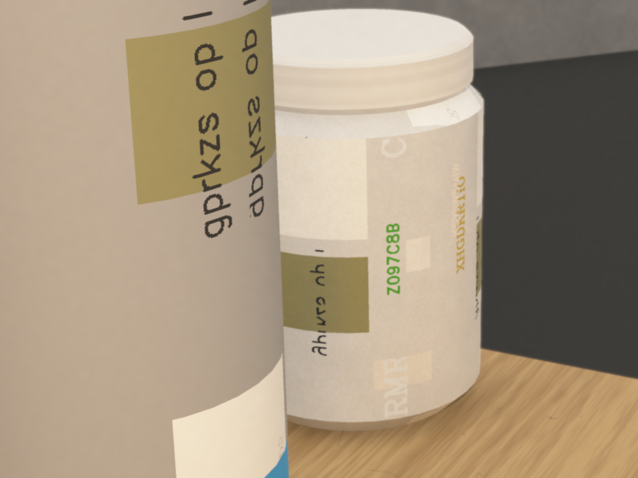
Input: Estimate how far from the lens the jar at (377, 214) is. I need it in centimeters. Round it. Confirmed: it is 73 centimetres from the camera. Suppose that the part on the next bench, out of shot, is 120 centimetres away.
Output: 73 centimetres.
